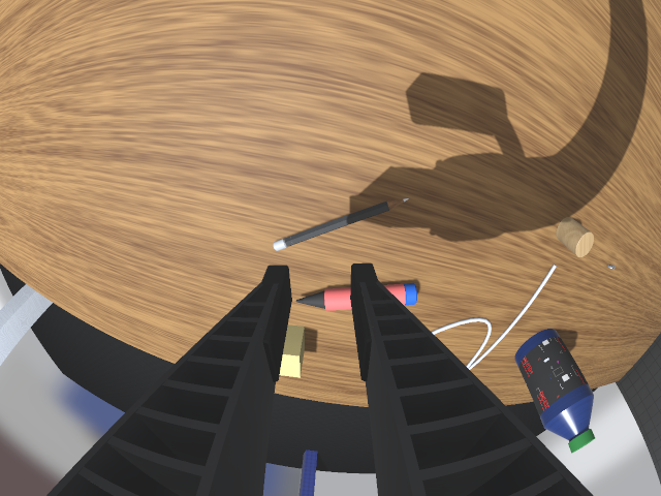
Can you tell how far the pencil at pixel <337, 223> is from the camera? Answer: around 0.177 m
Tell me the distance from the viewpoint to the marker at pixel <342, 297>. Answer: around 0.199 m
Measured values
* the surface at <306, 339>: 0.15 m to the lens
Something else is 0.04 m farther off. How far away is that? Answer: 0.19 m
